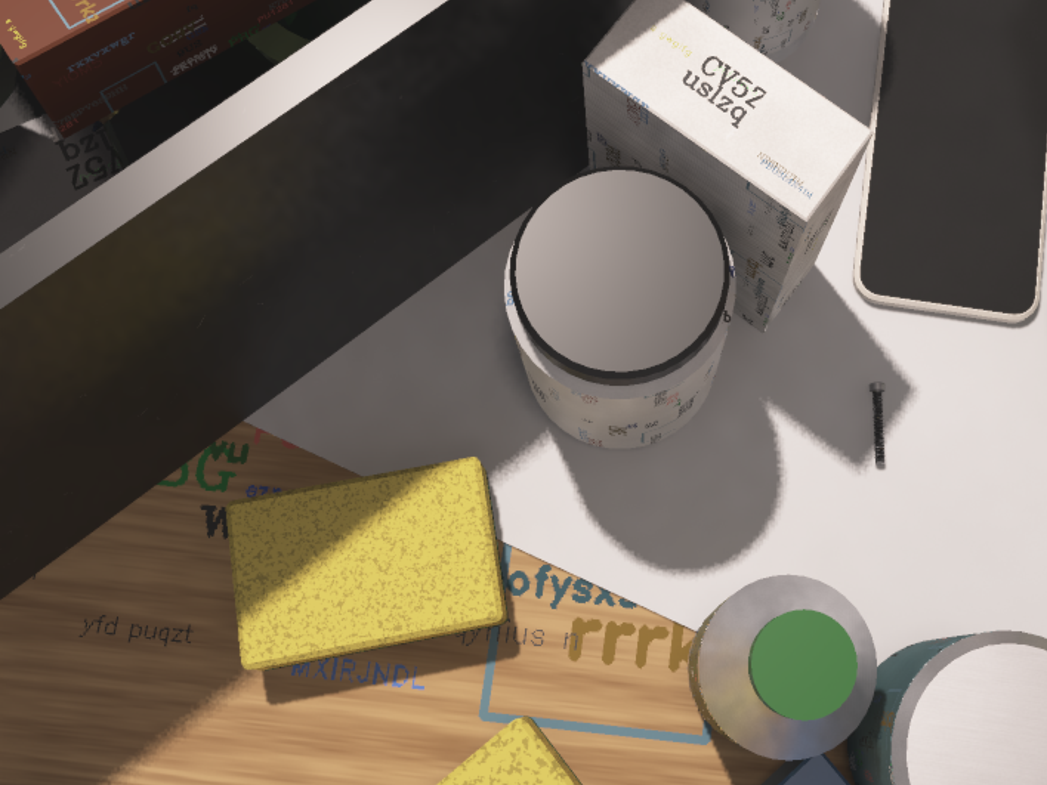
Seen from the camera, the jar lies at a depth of 489 millimeters.
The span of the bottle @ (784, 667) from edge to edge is 56 millimeters.
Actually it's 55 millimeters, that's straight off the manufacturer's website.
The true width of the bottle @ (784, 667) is 55 millimeters.
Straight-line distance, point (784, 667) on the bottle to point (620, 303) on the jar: 117 millimeters.
